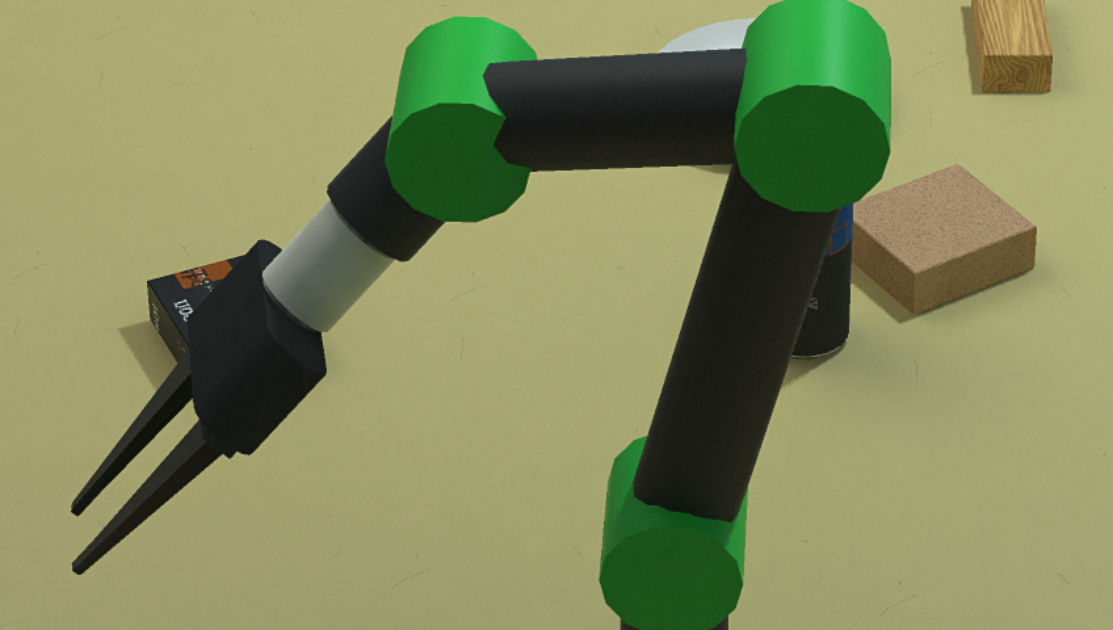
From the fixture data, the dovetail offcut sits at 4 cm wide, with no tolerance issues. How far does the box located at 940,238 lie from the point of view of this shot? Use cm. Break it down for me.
Actual size ≈ 9.7 cm
Edges: (860, 267), (1013, 207)
Size in pixels = sqrt((1013 - 860)^2 + (267 - 207)^2) = 164 px
Focal length ≈ 4240 px
Depth = focal length * actual size / size in pixels = 4240 * 9.7 / 164 = 250.8 cm
